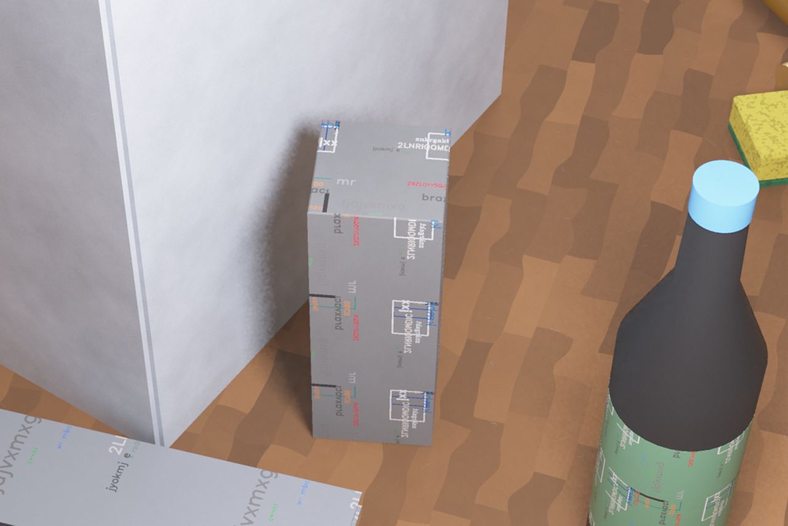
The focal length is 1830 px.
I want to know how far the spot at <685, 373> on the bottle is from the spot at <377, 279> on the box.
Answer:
19.4 centimetres
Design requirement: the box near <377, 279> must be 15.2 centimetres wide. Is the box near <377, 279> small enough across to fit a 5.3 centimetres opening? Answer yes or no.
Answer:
No
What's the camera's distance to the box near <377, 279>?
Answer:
It's about 100.1 centimetres away.
